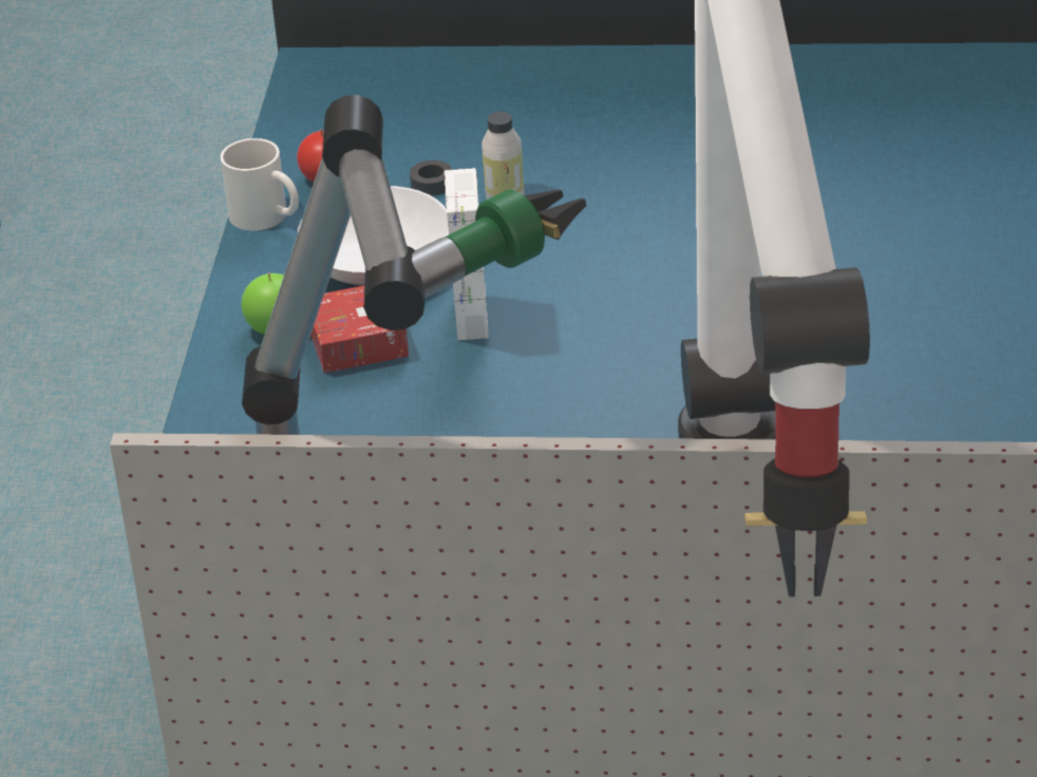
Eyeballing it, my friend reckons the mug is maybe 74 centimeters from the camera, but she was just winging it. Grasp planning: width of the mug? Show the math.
Depth: about 349.3 cm
Opposite edges: (225, 188), (289, 179)
Size in pixels = sqrt((289 - 225)^2 + (188 - 179)^2) = 65 px
Focal length: about 2870 px
Real size = depth * size in pixels / focal length = 349.3 * 65 / 2870 = 7.9 cm
